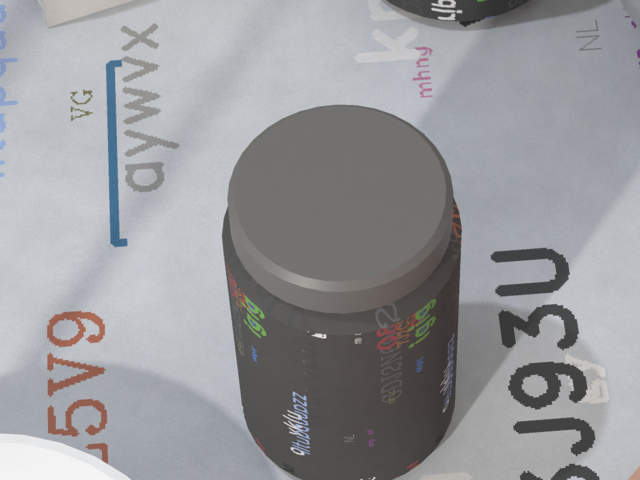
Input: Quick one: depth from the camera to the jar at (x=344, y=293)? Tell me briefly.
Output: The jar at (x=344, y=293) sits 60.8 cm from the camera.
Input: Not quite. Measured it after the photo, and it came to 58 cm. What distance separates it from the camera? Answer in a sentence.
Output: The jar at (x=344, y=293) has a depth from the camera of 58 cm.
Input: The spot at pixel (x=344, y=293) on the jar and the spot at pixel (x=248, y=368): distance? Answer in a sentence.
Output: In the real scene, the spot at pixel (x=344, y=293) on the jar and the spot at pixel (x=248, y=368) are separated by 6.6 cm, point to point.
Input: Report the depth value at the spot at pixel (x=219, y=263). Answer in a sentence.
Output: The camera is separated from the spot at pixel (x=219, y=263) by 71.6 cm.
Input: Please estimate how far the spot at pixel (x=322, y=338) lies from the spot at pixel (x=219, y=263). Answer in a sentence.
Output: The straight-line distance between the spot at pixel (x=322, y=338) and the spot at pixel (x=219, y=263) is 12.7 cm.
